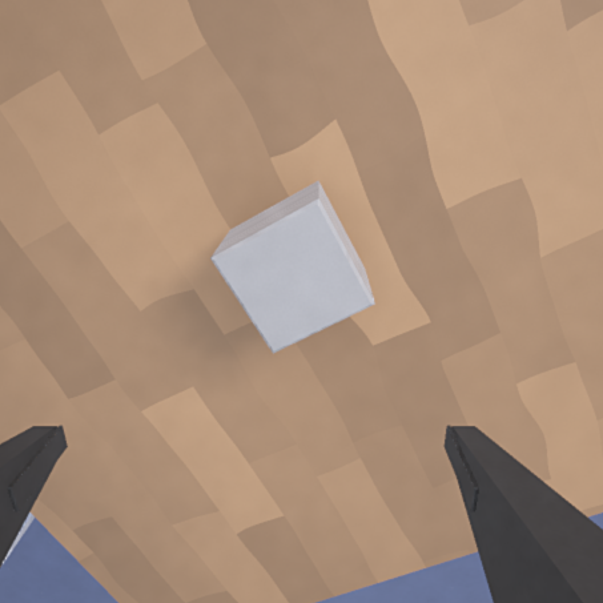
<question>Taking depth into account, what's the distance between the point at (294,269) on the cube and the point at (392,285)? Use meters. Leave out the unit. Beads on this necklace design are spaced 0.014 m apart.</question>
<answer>0.065</answer>
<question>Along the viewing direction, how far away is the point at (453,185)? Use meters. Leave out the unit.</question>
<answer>0.195</answer>
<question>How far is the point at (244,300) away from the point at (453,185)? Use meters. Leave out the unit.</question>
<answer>0.101</answer>
